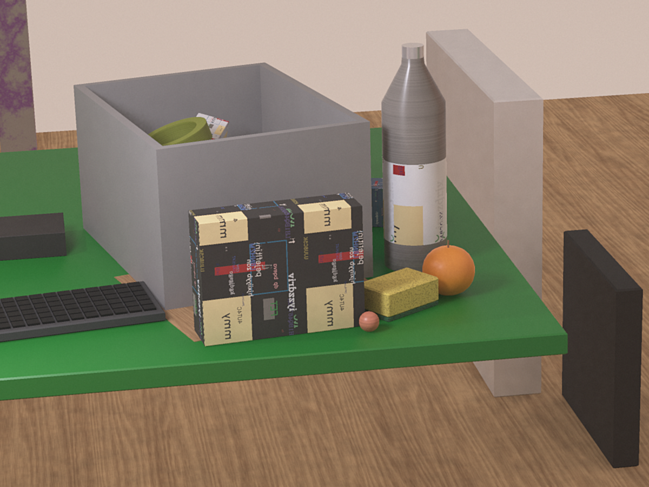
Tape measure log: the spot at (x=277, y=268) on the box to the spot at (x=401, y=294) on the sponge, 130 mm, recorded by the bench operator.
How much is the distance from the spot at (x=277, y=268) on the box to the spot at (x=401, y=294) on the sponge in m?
Using the given value, 0.13 metres.

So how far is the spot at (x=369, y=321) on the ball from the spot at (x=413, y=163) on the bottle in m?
I get 0.21 metres.

